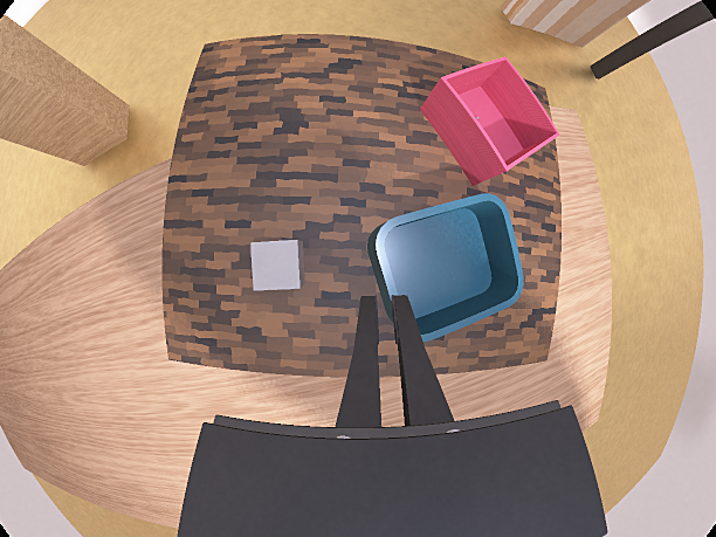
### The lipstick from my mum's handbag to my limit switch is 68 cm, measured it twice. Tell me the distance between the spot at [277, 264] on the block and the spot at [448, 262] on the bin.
Measured in 3D, the distance from the spot at [277, 264] on the block to the spot at [448, 262] on the bin is 17.3 cm.

